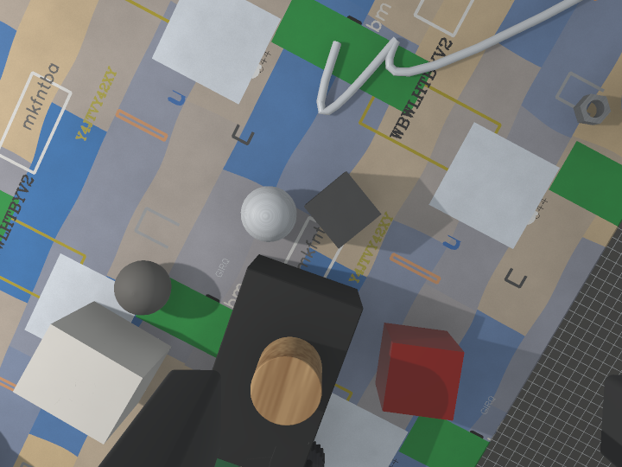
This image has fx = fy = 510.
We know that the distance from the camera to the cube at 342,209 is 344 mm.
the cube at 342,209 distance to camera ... 344 mm.
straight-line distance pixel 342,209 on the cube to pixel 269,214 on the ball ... 50 mm.
